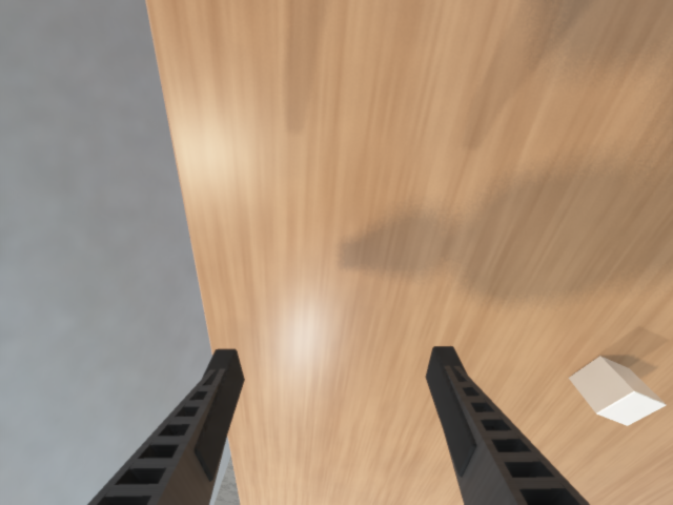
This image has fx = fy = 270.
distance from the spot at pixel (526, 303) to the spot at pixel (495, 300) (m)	0.018
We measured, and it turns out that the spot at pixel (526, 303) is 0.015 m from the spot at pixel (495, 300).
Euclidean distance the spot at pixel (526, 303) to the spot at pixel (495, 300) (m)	0.015
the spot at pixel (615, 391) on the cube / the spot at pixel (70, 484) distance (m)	0.493
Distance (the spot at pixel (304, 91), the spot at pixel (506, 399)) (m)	0.204
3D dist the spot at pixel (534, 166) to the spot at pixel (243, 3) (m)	0.114
